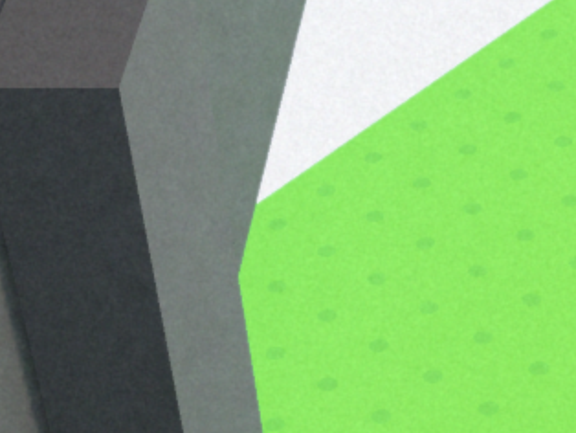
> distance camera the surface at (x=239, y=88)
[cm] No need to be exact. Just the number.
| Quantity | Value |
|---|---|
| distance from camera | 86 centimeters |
86
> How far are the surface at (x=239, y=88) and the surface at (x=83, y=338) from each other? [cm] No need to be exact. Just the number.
28
